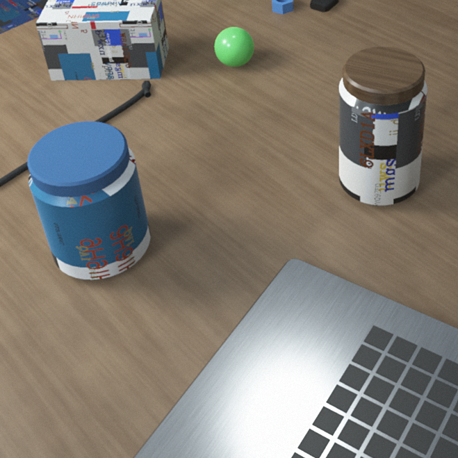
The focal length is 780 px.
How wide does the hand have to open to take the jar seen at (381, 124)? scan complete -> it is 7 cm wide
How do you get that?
True span = 7.0 cm (given)
There's nothing to calculate: the width is 7.0 cm.
